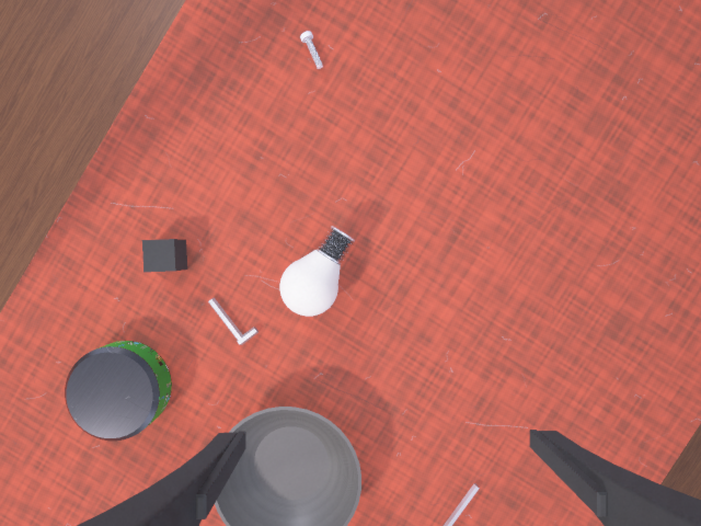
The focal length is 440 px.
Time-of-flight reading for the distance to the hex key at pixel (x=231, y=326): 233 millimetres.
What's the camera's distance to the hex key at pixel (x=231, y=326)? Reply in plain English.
233 millimetres, going by the figure you gave.
